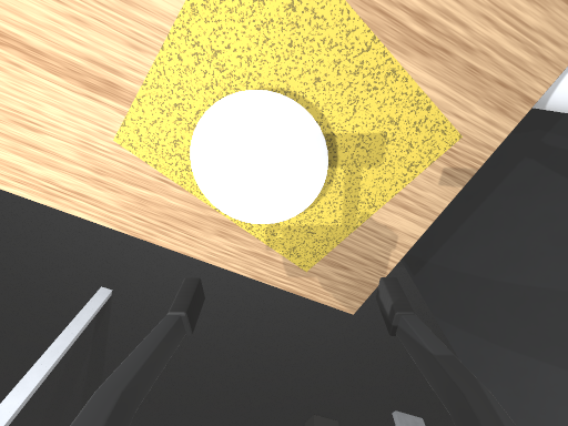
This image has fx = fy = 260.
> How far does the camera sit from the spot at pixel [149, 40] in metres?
~0.279 meters.
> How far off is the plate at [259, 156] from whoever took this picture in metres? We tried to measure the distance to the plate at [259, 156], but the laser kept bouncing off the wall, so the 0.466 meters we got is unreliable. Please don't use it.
~0.333 meters.
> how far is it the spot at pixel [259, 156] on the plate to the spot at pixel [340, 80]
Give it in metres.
~0.128 meters.
